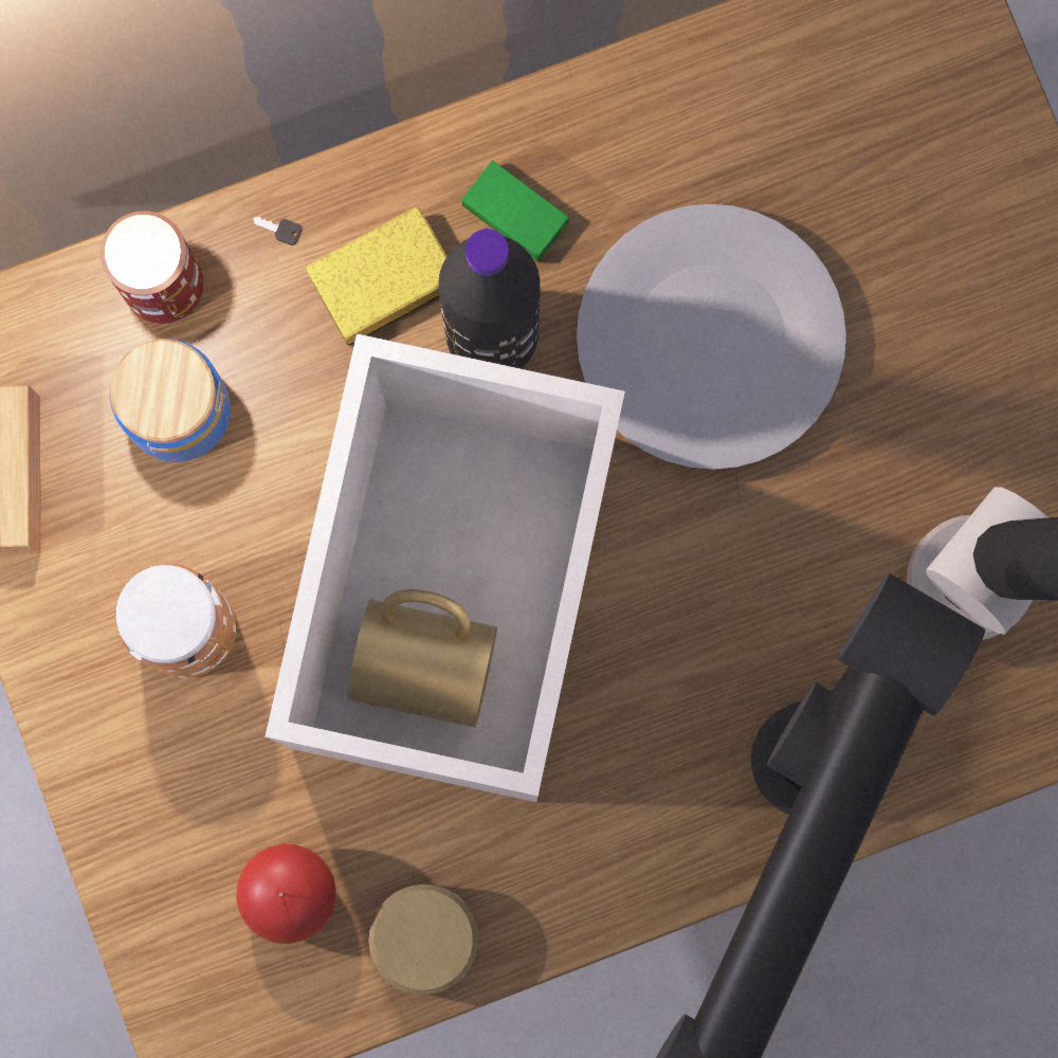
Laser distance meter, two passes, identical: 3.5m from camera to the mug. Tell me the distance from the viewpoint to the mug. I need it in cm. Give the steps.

Depth = 350.0 cm (from the question)
Answer: 350.0 cm
